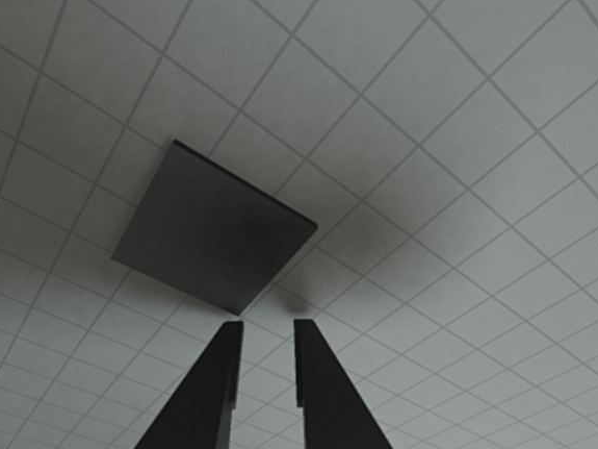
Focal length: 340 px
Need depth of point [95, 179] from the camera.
95 mm
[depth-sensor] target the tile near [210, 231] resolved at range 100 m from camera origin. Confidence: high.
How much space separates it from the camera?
That 100 m doesn't fit this picture. I'd estimate 102 mm.
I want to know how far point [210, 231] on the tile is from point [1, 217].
65 mm
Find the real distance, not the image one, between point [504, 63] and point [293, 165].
56 mm
